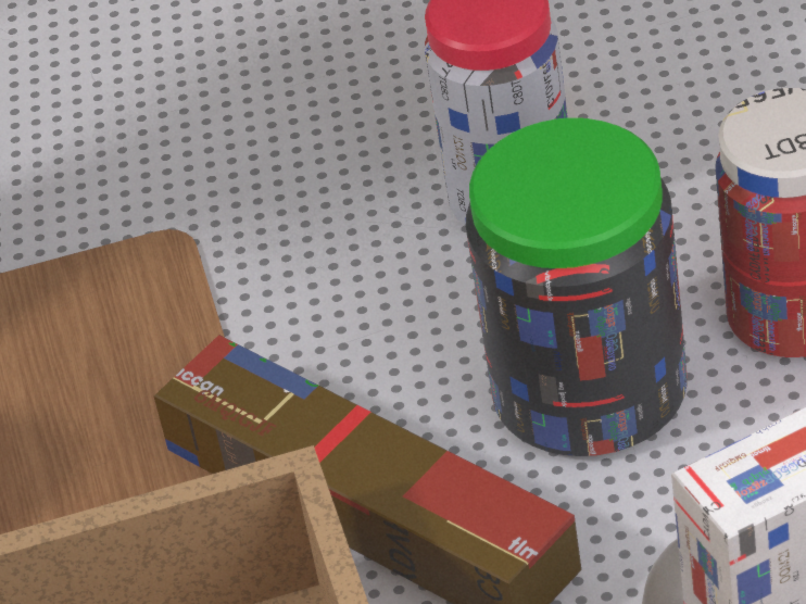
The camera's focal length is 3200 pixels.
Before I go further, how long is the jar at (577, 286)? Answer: roughly 0.15 meters
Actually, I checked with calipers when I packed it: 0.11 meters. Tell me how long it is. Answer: 0.11 meters
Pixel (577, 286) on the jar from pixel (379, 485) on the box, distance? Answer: roughly 0.09 meters
